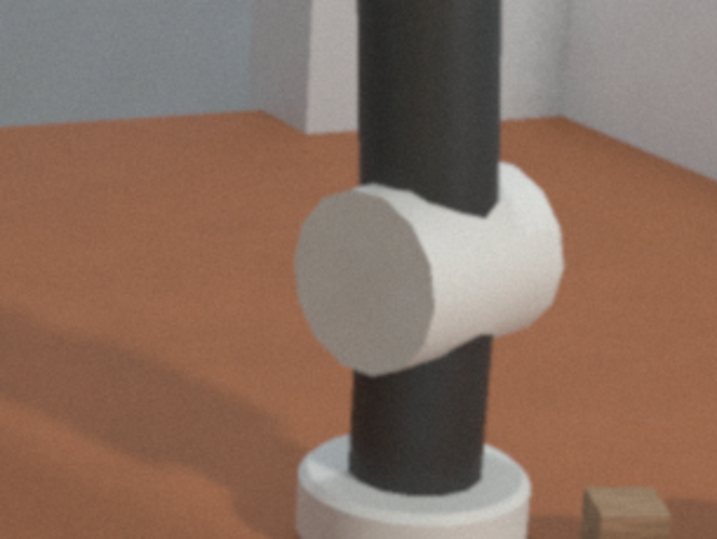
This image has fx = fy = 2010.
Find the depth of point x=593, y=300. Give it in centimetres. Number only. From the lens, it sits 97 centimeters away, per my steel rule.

97

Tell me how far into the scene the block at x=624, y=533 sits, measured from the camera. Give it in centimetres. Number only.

67.4

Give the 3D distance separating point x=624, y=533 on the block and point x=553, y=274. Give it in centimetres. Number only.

8.9

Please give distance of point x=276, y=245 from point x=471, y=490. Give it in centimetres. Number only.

36.8

